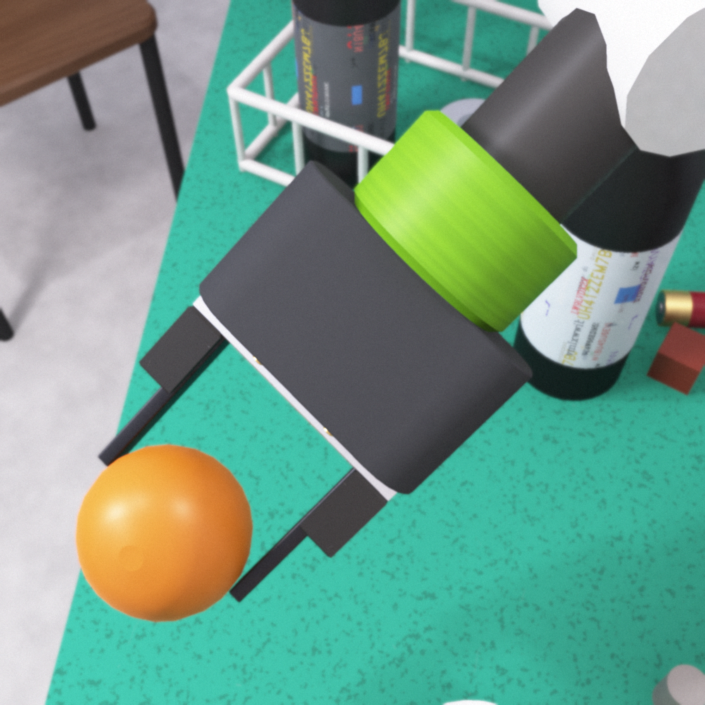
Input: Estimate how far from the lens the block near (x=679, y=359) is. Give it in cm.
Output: 58.4 centimetres
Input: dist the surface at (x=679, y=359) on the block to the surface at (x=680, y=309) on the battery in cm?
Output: 4.8 centimetres
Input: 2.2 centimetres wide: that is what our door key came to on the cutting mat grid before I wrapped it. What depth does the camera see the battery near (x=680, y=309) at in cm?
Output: 61.6 centimetres
